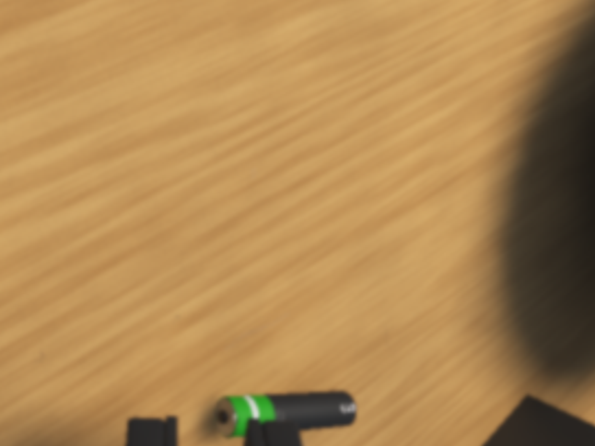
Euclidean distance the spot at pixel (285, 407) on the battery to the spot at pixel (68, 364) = 61 mm
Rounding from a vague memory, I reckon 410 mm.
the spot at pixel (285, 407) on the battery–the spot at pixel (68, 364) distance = 61 mm
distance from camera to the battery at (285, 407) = 142 mm
